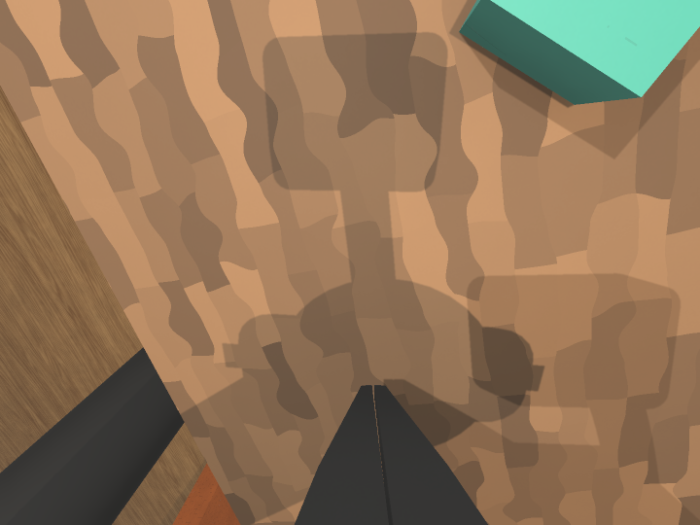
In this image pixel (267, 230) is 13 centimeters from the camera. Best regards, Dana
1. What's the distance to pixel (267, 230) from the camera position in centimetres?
Seen from the camera, pixel (267, 230) lies at a depth of 13 centimeters.
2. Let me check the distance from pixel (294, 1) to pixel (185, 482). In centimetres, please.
Pixel (294, 1) and pixel (185, 482) are 167.7 centimeters apart.
